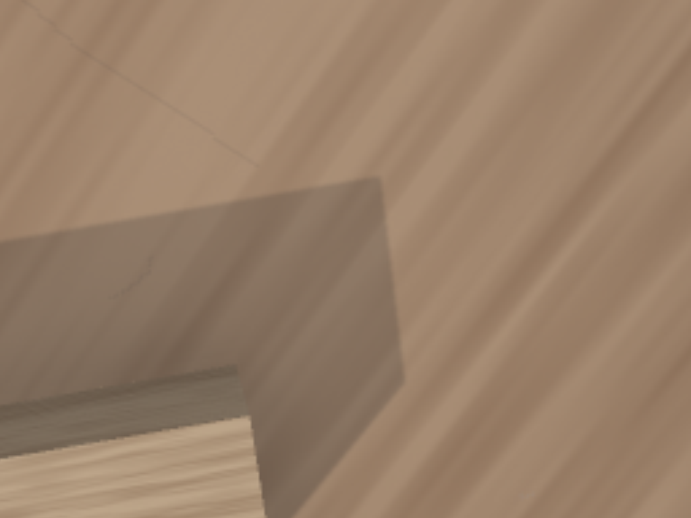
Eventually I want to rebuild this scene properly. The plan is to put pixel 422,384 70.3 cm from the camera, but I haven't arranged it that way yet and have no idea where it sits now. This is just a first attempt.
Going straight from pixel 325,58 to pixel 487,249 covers 3.9 cm.
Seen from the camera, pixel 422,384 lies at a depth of 22 cm.
